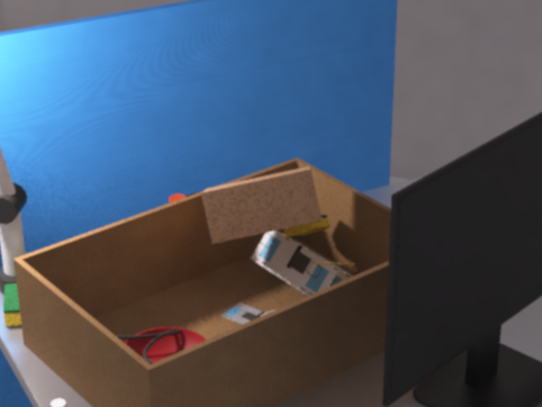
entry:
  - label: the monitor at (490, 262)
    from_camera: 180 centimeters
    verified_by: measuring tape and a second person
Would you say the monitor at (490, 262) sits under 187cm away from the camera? yep
